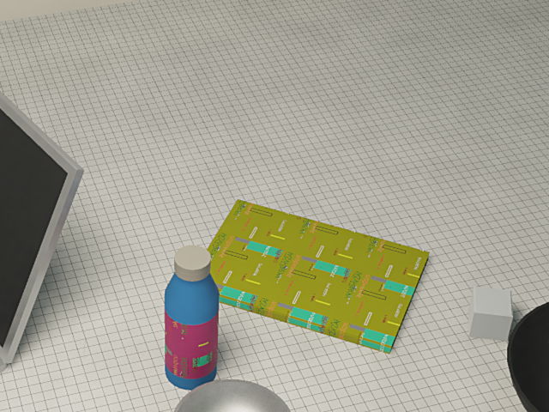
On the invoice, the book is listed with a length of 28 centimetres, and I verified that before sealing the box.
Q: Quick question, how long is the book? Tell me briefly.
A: 28 centimetres, going by the figure you gave.
